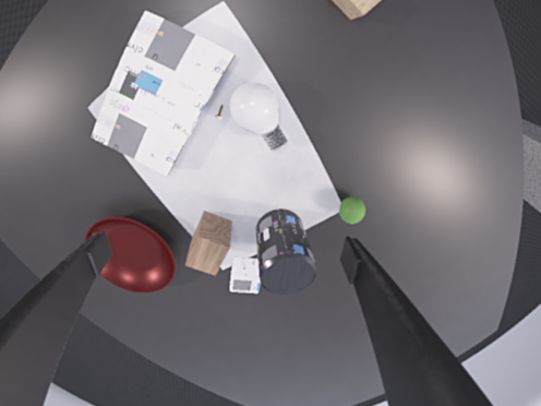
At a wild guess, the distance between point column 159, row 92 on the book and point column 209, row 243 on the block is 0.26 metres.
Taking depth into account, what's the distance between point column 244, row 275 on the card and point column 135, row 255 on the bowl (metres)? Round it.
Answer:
0.2
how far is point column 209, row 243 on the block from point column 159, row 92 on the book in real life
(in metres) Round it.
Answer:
0.2
